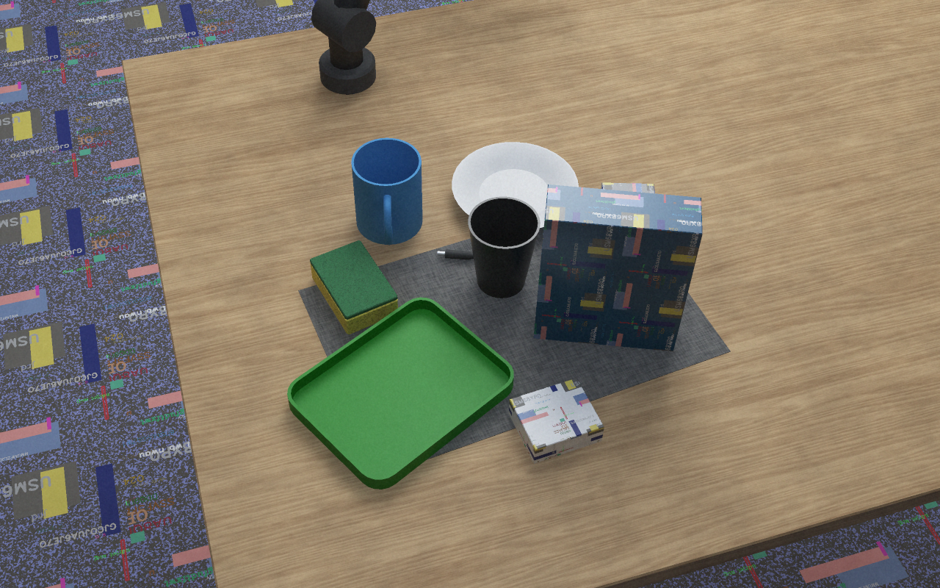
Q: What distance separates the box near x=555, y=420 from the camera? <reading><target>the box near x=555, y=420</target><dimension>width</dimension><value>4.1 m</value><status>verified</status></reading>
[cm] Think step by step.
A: 4.1 m can't be right, so I'll go by the picture.
Actual size ~ 8.9 cm
Opposite edges: (518, 432), (592, 407)
Size in the image = sqrt((592 - 518)**2 + (432 - 407)**2) = 78 px
Focal length ~ 1140 px
Distance = focal length * actual size / size in the image = 1140 * 8.9 / 78 = 130.1 cm
